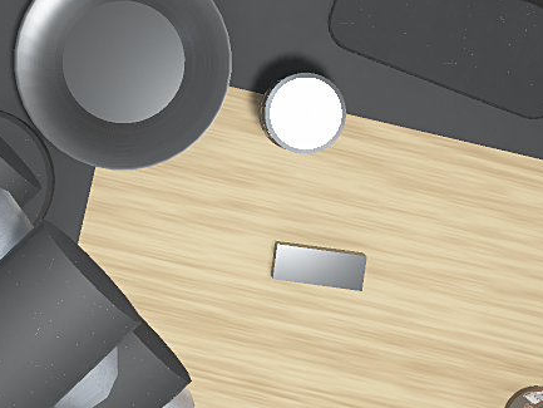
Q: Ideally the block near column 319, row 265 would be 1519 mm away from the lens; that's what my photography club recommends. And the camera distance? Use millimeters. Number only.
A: 1272
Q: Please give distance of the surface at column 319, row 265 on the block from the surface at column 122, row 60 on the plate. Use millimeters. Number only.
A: 251
